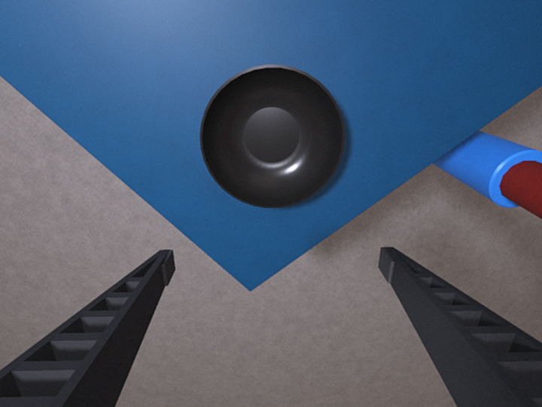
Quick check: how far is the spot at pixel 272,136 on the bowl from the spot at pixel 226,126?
Roughly 64 mm in a straight line.
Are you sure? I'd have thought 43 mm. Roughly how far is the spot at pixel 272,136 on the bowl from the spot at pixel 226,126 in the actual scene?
They're about 64 mm apart.
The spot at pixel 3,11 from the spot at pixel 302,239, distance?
I'd say 481 mm.
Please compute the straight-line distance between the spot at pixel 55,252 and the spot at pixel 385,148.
Roughly 1689 mm.
